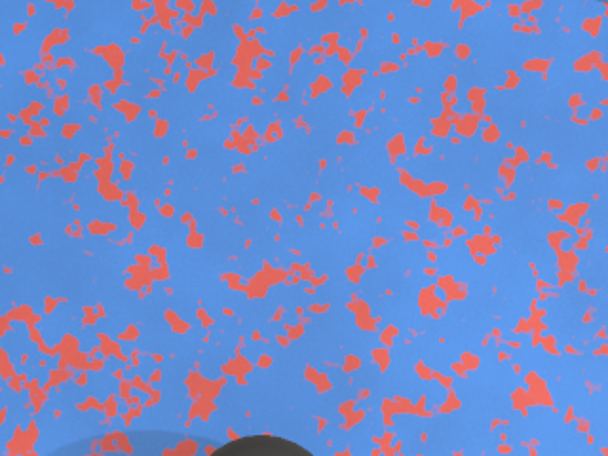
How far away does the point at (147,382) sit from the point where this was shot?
It's 372 millimeters away.
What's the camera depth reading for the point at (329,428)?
I'd say 371 millimeters.
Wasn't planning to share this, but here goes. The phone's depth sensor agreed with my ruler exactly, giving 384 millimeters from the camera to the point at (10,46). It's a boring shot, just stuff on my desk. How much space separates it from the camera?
It's 384 millimeters, as stated.
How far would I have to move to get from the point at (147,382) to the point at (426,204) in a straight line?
I get 99 millimeters.
